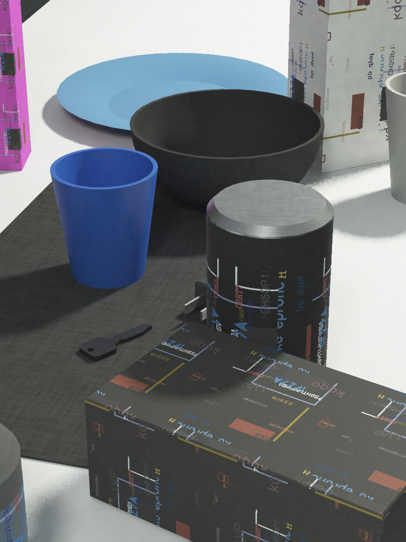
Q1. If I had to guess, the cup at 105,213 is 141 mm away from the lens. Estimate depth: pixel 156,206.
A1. approx. 928 mm

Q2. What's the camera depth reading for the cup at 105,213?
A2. approx. 780 mm

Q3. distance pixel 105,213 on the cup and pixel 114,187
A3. approx. 19 mm

